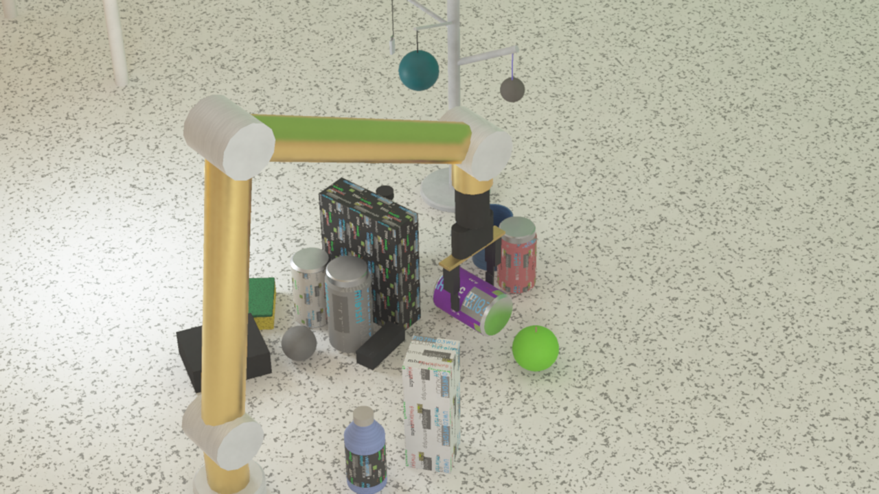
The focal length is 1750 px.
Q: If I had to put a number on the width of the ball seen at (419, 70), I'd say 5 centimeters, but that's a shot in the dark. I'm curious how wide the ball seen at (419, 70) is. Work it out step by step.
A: Depth ≈ 280.6 cm
Endpoints: (398, 70), (439, 70)
Size in pixels = 439 − 398 = 41 px
True size = depth × size in pixels ÷ focal length = 280.6 × 41 ÷ 1750 = 6.6 cm
